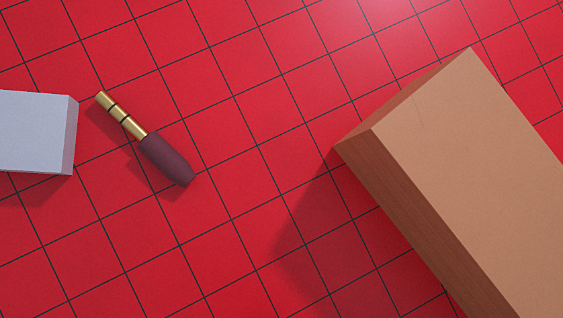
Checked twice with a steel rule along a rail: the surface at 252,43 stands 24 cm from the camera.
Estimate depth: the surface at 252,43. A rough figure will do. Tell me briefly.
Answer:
It's 24 cm away.
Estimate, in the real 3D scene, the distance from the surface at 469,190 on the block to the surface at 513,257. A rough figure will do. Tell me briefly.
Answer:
Straight line: 3 cm.
